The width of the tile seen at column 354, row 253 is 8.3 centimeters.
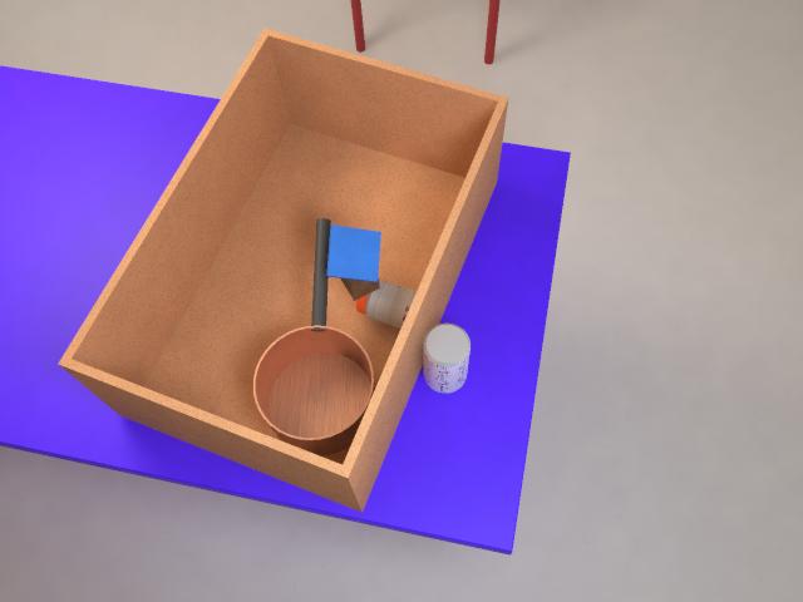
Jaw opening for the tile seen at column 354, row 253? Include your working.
True span ≈ 8.3 cm, as given
There's nothing to calculate: the width is 8.3 cm.
